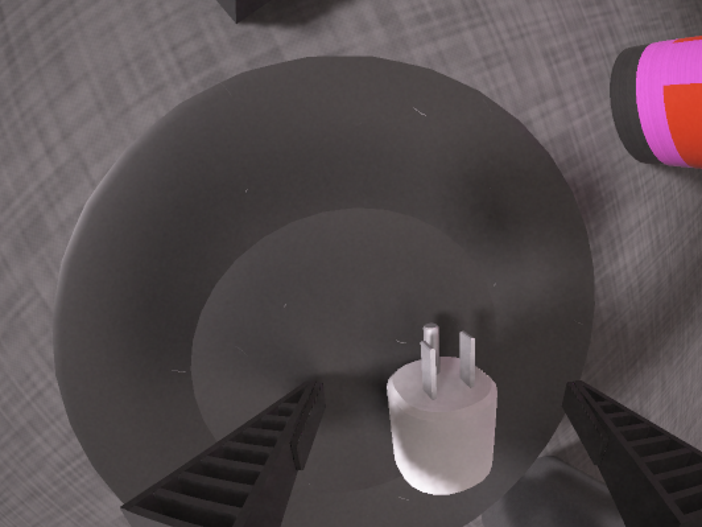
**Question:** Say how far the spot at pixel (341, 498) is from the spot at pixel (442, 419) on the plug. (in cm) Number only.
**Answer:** 7

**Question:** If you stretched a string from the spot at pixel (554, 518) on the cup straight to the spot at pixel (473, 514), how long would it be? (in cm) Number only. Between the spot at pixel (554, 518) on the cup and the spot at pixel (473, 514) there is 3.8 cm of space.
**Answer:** 3.8

